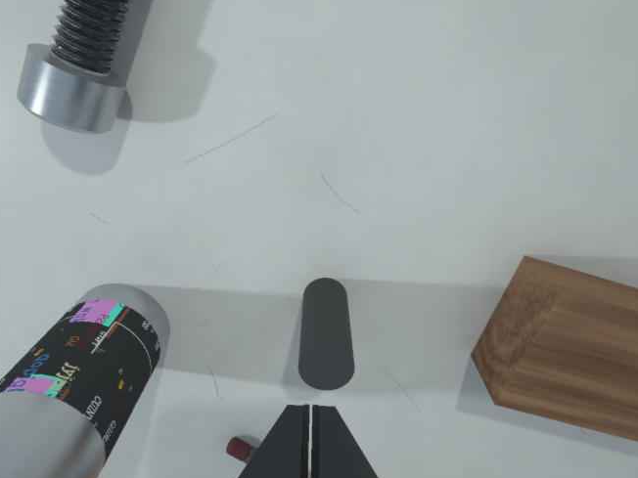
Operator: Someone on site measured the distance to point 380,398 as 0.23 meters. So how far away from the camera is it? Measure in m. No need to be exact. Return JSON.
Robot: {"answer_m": 0.23}
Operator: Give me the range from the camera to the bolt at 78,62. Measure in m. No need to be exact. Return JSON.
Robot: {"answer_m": 0.15}
